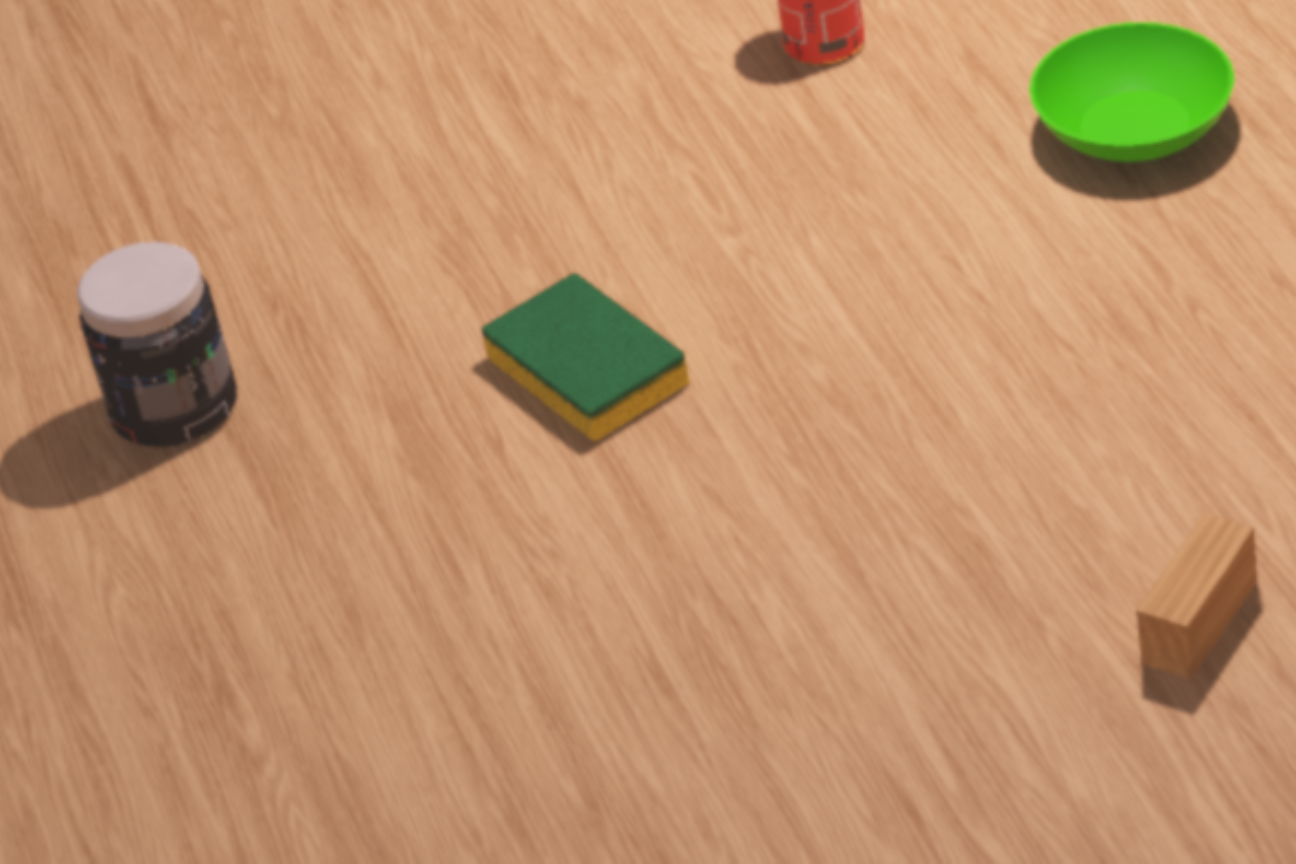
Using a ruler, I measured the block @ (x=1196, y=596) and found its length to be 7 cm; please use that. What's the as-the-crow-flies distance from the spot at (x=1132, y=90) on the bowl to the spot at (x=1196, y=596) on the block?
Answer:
It comes to 38 cm.
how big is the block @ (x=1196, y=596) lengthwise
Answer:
The stated value is 7 cm.
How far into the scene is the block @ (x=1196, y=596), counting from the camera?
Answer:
153 cm.
